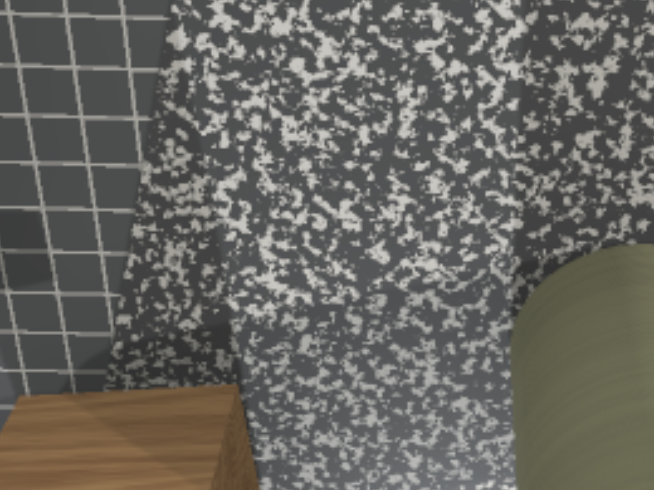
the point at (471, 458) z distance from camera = 9.9 inches
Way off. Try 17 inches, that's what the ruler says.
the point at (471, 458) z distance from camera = 17 inches
